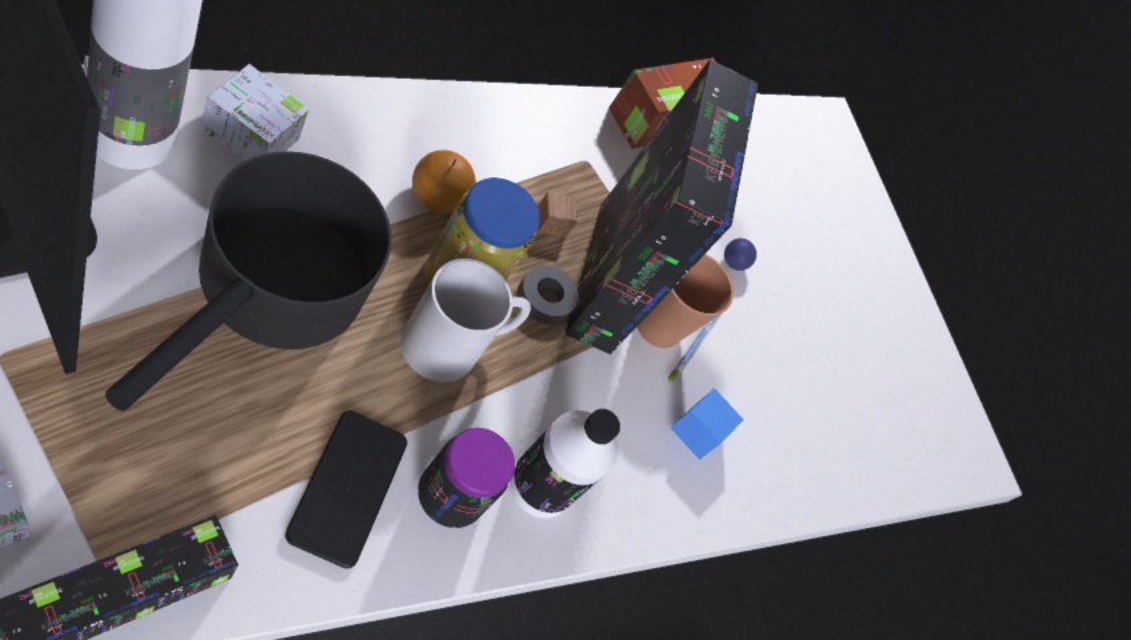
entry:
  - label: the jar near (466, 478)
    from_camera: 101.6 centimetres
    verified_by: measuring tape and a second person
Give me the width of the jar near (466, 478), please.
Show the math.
Depth ~ 101.6 cm (as stated)
Edge pixels: (440, 451), (492, 503)
Span in the image = sqrt((492 - 440)**2 + (503 - 451)**2) = 74 px
Focal length ~ 1130 px
Physical span = depth * span in the image / focal length = 101.6 * 74 / 1130 = 6.7 cm
